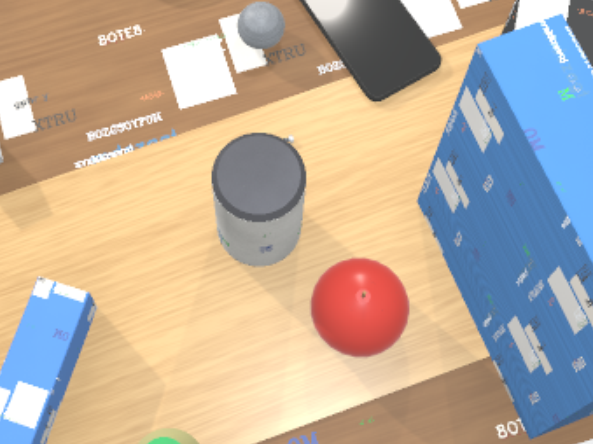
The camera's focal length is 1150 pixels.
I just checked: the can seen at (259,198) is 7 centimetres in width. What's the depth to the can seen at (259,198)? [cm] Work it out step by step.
True size ≈ 7.0 cm (from the question)
Endpoints: (214, 200), (303, 200)
Size in pixels = 303 - 214 = 89 px
Depth = focal length · true size / size in pixels = 1150 · 7.0 / 89 = 90.4 cm
